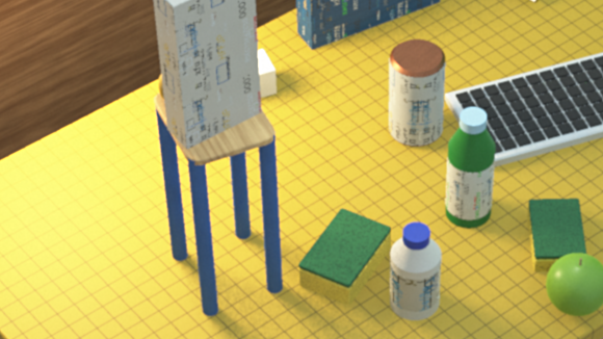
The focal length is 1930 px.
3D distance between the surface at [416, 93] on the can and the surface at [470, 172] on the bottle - 14 cm
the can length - 13 cm
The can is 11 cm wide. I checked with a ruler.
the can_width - 11 cm
